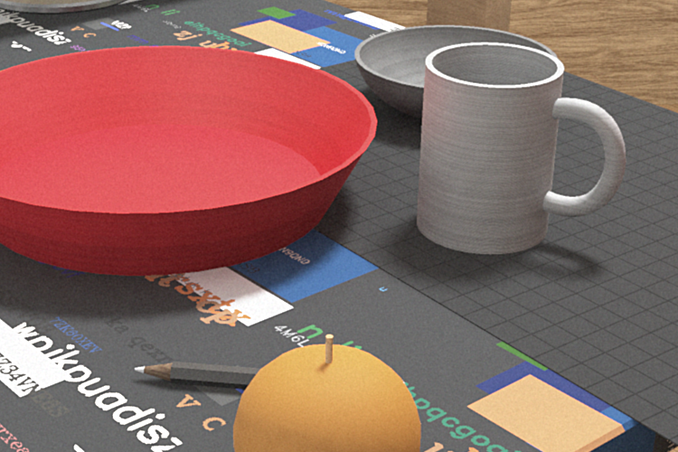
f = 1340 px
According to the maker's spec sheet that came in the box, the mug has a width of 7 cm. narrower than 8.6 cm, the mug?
Yes
